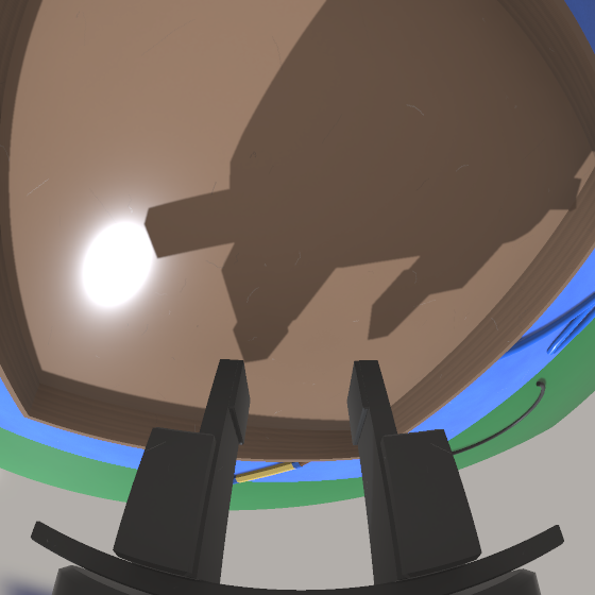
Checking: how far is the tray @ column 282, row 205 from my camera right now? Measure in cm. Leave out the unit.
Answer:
6.5
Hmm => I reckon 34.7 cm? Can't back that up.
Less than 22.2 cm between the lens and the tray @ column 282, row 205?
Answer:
Yep.
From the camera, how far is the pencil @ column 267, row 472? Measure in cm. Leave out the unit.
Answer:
19.1
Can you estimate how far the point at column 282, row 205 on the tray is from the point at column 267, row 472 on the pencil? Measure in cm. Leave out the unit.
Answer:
19.8
